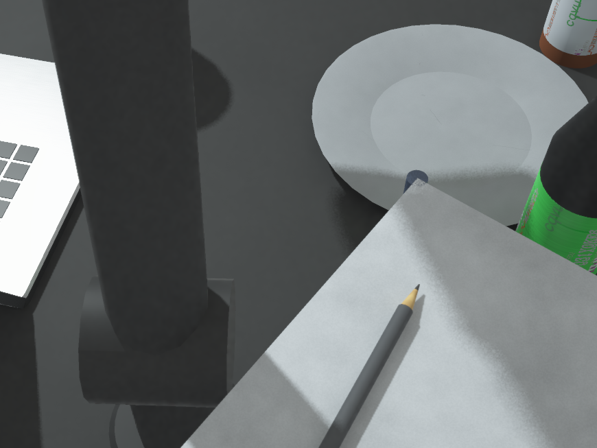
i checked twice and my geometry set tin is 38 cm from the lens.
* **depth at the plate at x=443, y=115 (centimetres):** 72
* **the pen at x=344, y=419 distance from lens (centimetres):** 37
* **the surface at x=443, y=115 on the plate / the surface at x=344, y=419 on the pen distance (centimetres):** 40.5
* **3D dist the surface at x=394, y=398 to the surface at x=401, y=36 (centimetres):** 45.5
